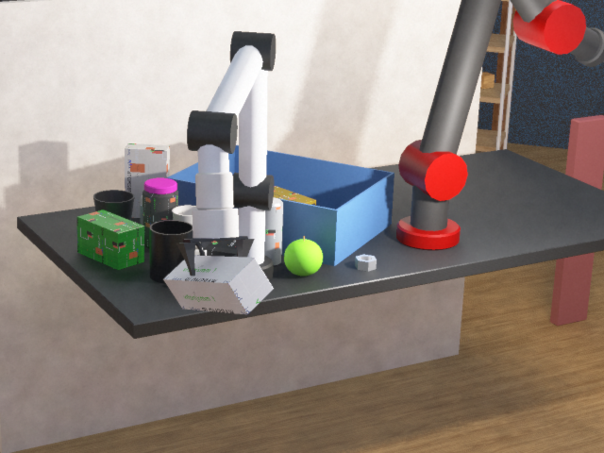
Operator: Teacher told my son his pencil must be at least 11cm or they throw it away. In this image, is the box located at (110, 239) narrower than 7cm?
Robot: No.
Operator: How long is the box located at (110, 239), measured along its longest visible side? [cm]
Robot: 15
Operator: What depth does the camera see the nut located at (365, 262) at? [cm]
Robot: 281
